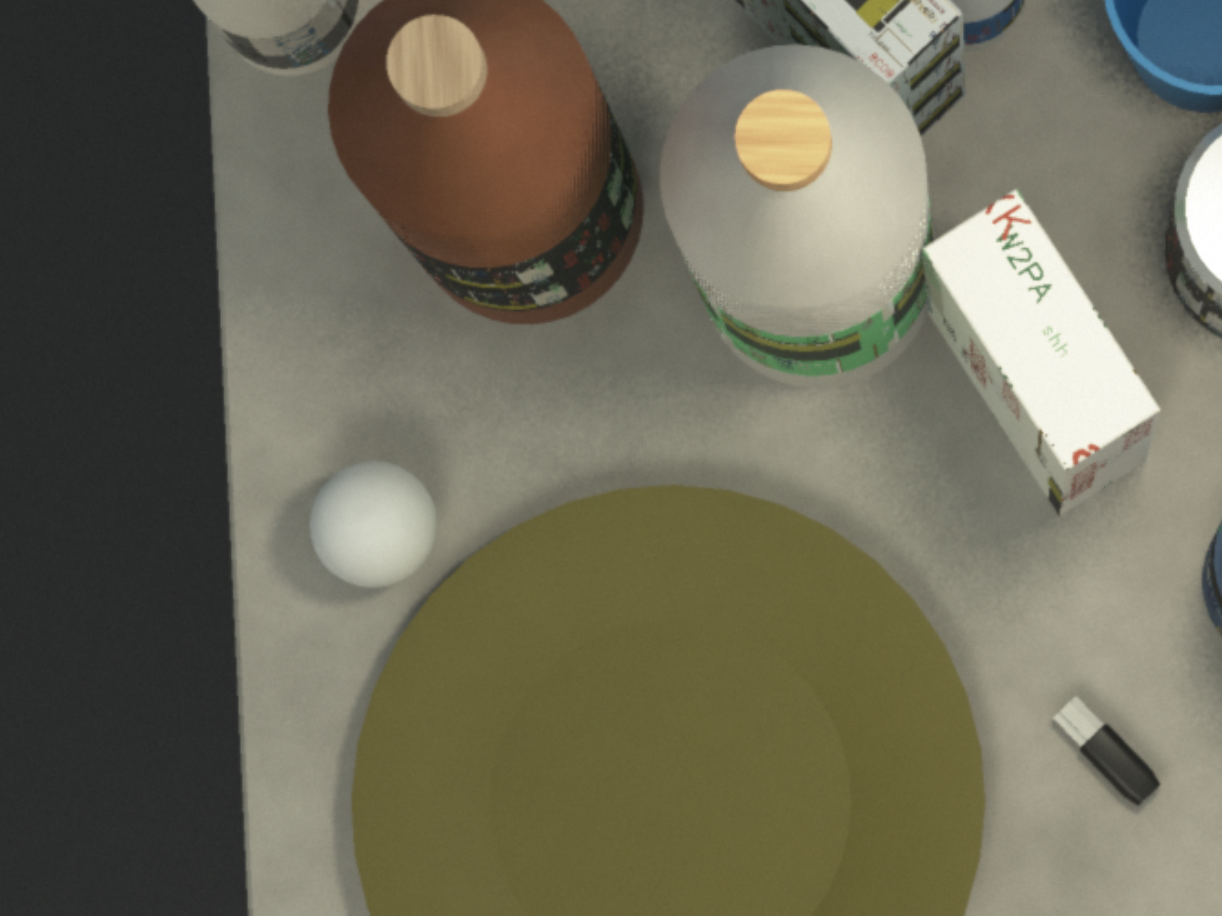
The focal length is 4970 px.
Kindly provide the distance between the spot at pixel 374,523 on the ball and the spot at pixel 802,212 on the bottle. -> 0.3 m
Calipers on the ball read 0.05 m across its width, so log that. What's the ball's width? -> 0.05 m
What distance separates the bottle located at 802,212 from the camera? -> 1.75 m
